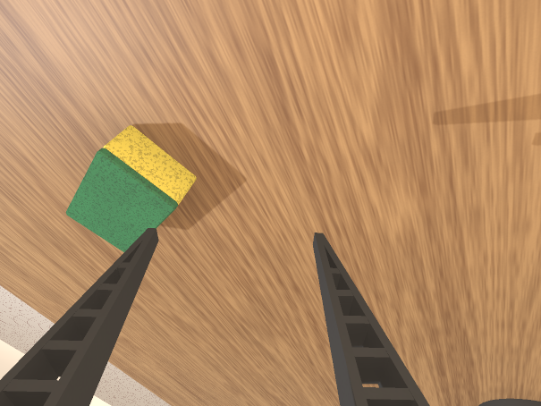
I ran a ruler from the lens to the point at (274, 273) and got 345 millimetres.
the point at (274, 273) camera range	345 millimetres
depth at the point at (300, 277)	338 millimetres
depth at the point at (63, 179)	326 millimetres
